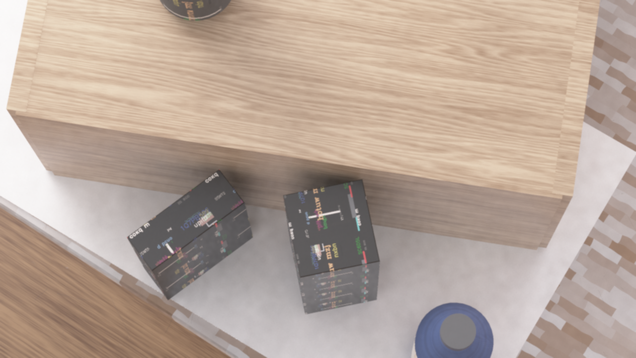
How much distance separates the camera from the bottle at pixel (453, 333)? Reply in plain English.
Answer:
Depth: 1.76 m.
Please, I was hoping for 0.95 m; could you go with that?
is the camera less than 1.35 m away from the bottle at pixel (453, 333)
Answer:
no
